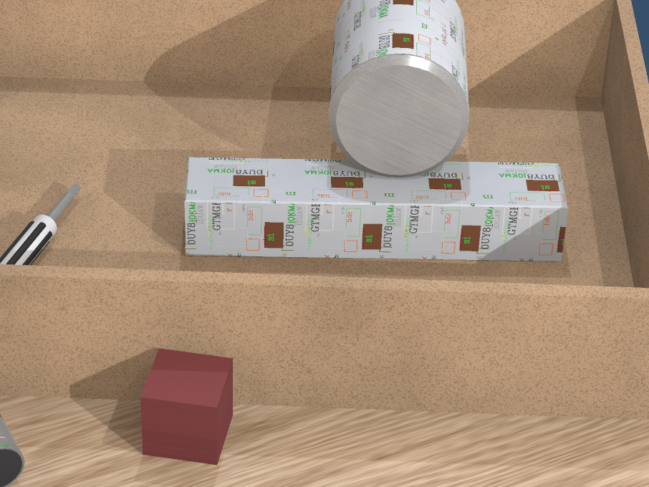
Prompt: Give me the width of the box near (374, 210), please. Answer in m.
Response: 0.045

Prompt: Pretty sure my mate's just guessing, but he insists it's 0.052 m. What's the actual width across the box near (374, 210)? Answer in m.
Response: 0.045

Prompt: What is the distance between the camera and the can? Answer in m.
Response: 1.001

